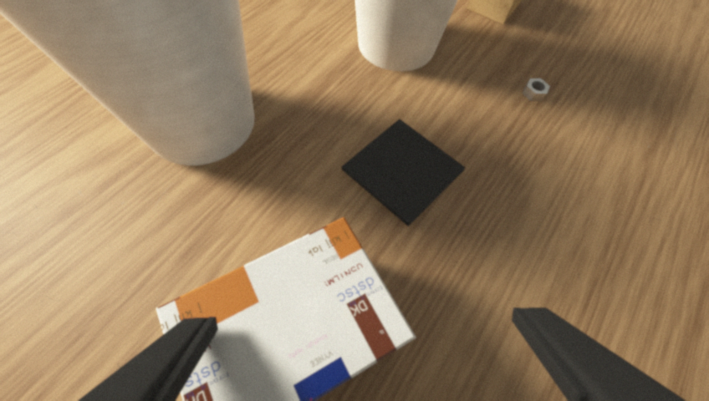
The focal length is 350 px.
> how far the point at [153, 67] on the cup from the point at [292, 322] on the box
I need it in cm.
Between the point at [153, 67] on the cup and the point at [292, 322] on the box, the distance is 10.2 cm.
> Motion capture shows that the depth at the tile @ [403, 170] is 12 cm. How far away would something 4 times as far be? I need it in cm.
It works out to 48 cm.
